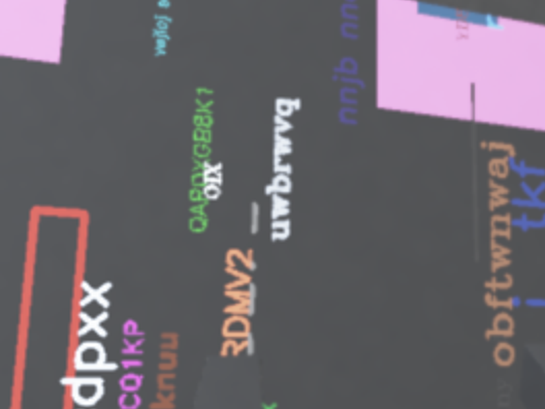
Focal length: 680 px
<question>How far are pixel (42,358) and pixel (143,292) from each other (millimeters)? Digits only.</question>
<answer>26</answer>
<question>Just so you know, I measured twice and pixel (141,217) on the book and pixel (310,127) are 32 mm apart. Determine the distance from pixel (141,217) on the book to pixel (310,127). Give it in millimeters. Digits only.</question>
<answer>32</answer>
